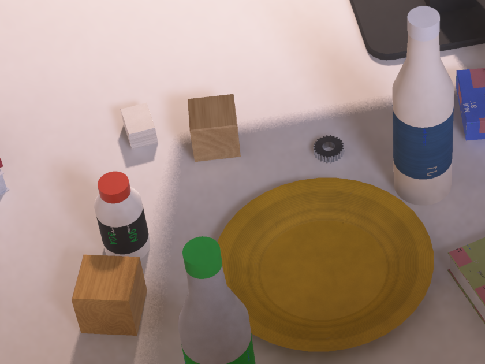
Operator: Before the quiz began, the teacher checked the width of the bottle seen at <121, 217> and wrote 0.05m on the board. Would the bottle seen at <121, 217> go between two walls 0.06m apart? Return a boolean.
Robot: true
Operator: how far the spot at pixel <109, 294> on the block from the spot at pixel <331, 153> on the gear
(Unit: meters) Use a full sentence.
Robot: The vector from the spot at pixel <109, 294> on the block to the spot at pixel <331, 153> on the gear has a length of 0.33m.
